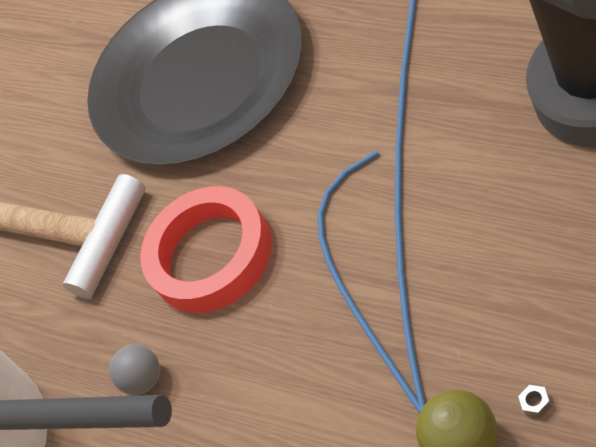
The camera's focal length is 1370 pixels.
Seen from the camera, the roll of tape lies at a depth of 43 inches.
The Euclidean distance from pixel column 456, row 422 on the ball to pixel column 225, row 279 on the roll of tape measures 10 inches.
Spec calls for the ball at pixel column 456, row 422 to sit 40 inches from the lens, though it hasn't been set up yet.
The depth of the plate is 50 inches.
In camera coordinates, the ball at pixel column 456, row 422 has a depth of 37 inches.
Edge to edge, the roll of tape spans 4 inches.
